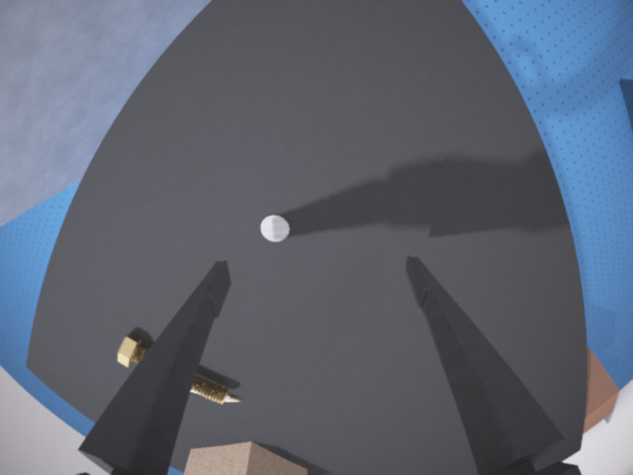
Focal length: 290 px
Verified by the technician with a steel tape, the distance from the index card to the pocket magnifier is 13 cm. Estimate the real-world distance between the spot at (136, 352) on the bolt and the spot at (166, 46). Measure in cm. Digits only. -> 70.8
